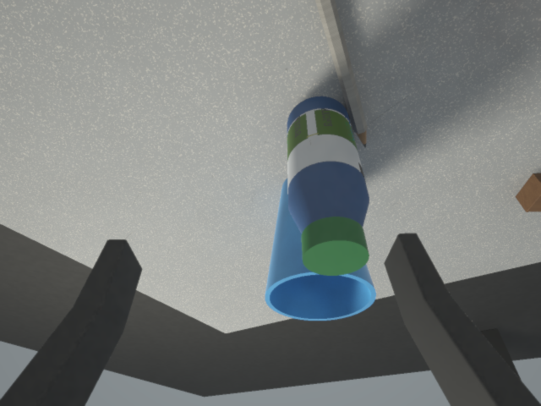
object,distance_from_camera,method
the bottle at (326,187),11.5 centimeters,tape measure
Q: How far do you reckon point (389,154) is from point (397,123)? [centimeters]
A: Approximately 2.2 centimeters.
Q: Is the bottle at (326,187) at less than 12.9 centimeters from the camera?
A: Yes.
